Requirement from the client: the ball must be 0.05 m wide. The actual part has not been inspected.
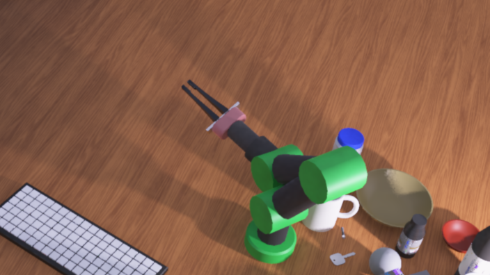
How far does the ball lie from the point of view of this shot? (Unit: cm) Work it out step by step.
Real size ≈ 6.0 cm
Opposite edges: (369, 264), (398, 256)
Apparent size = √((398 − 369)² + (264 − 256)²) = 30 px
Focal length ≈ 810 px
Depth = focal length × real size / apparent size = 810 × 6.0 / 30 = 162.0 cm
